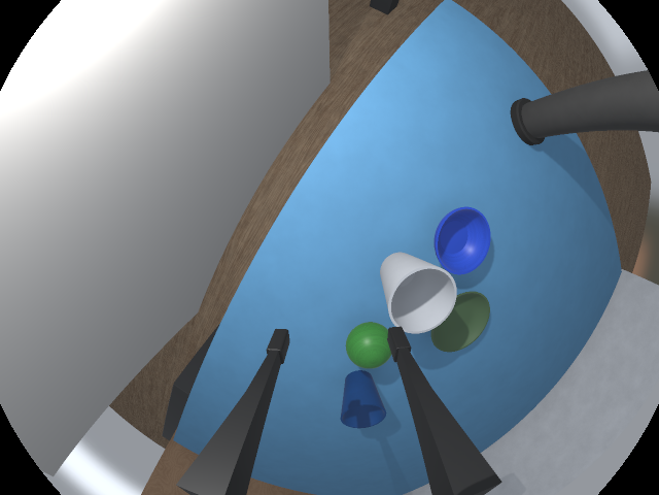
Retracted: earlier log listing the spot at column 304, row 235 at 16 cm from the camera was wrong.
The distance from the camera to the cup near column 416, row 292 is 30.1 cm.
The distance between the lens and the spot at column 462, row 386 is 39.4 cm.
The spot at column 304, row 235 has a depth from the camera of 31.8 cm.
